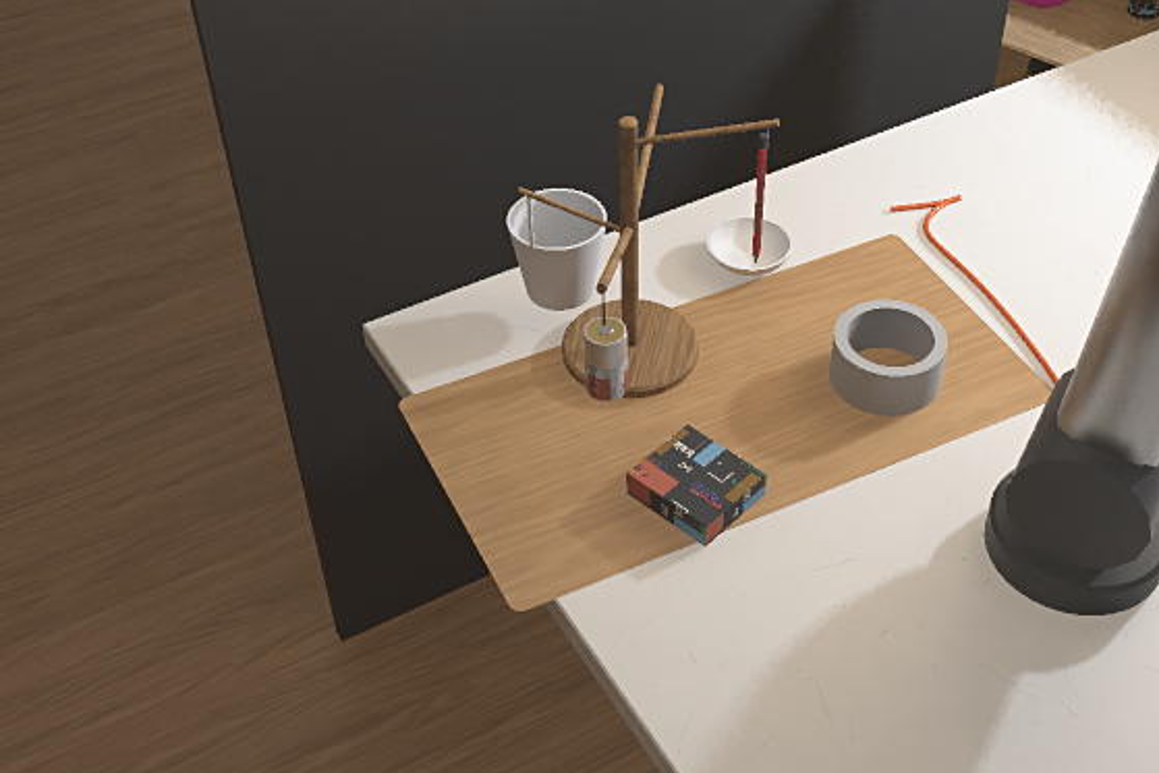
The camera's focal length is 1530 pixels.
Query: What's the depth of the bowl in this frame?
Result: ~1482 millimetres
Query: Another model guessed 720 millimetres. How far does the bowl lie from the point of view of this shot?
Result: ~1482 millimetres
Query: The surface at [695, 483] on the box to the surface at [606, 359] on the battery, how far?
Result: ~132 millimetres
